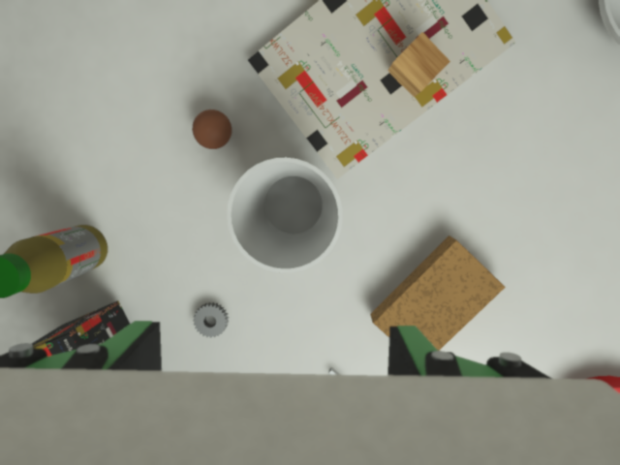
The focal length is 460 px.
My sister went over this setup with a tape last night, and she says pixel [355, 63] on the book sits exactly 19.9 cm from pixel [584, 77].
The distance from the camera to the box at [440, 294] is 40.7 cm.
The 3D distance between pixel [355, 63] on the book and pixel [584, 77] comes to 19.9 cm.
